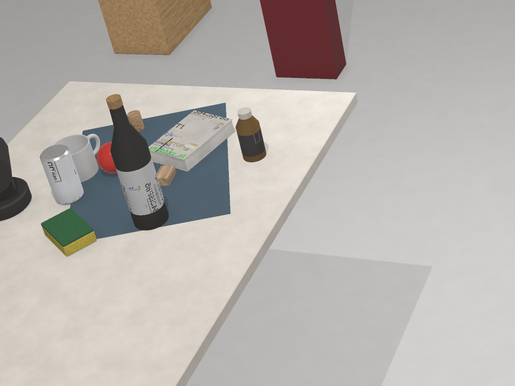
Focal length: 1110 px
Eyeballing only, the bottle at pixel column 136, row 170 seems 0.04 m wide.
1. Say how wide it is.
I'd say 0.07 m.
